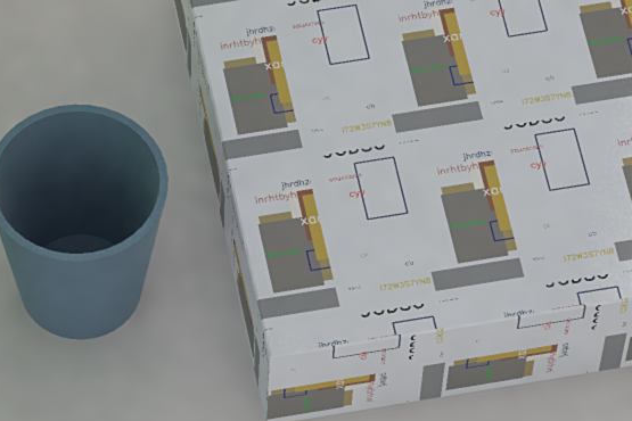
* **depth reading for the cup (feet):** 5
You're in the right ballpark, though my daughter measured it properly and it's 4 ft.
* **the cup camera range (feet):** 4
